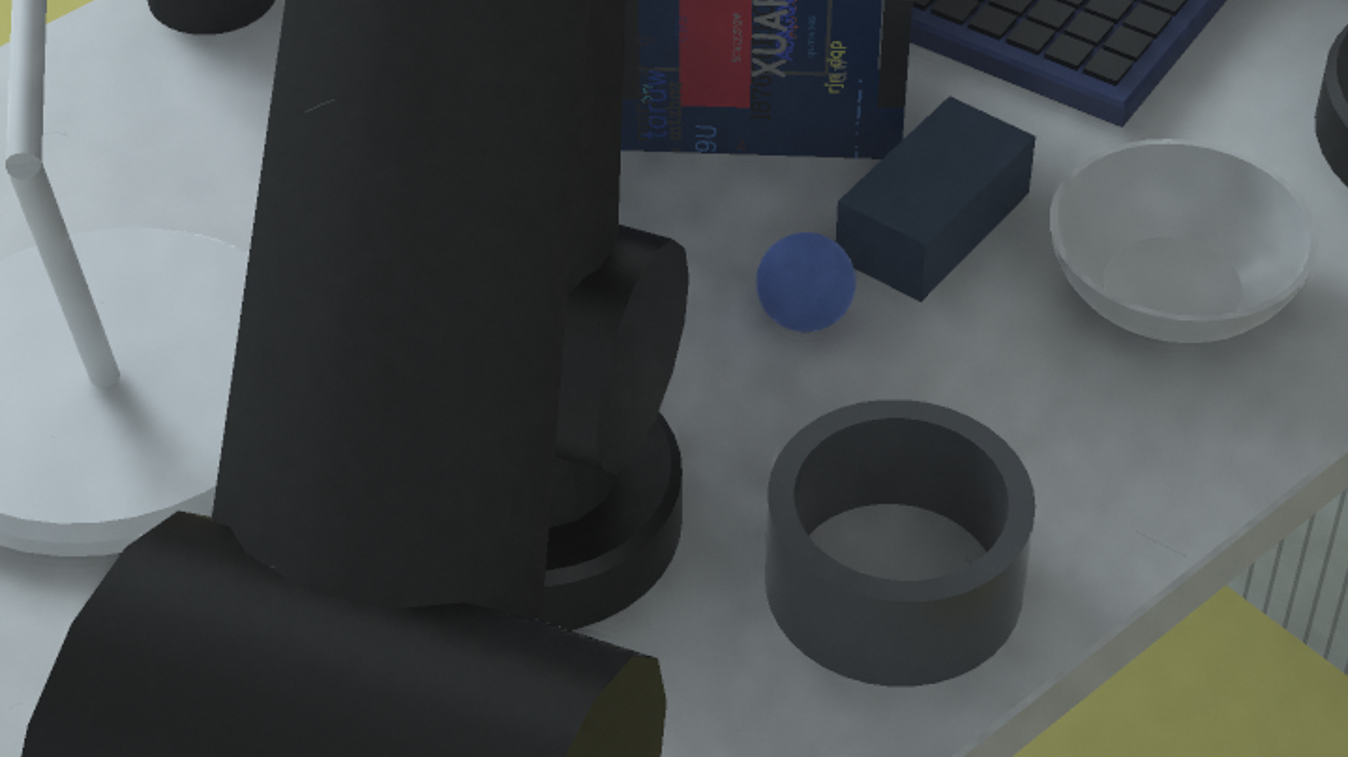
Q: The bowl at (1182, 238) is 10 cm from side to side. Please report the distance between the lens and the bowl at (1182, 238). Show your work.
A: Actual size = 10.0 cm (given)
Edge pixels: (1052, 240), (1317, 240)
Size in the image = 1317 − 1052 = 265 px
Focal length ≈ 2670 px
Depth = focal length × actual size / size in the image = 2670 × 10.0 / 265 = 100.8 cm
